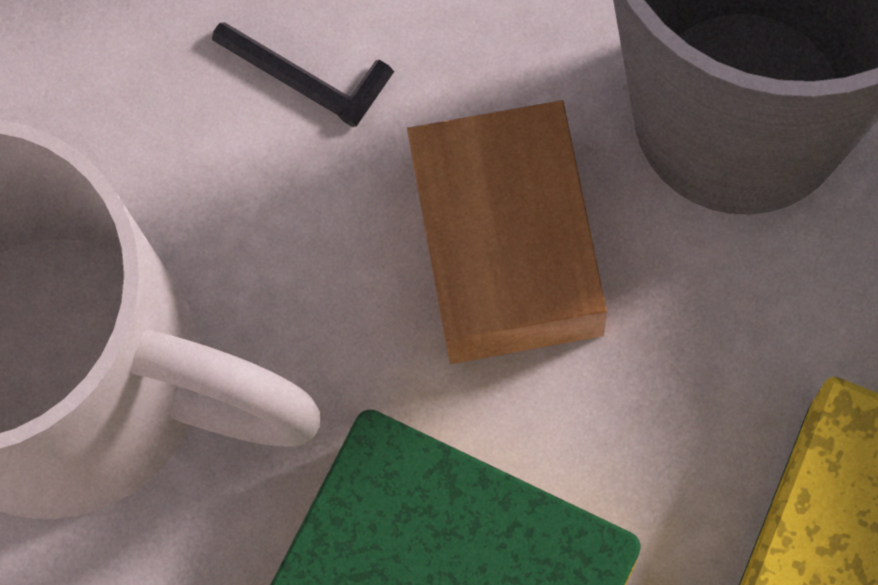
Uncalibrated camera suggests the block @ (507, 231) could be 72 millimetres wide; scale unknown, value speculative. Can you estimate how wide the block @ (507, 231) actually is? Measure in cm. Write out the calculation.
Distance from the camera ≈ 46.7 cm
Opposite edges: (428, 246), (587, 217)
Apparent size = √((587 - 428)² + (246 - 217)²) = 162 px
Focal length ≈ 1990 px
Actual size = distance from the camera · apparent size / focal length = 46.7 · 162 / 1990 = 3.8 cm
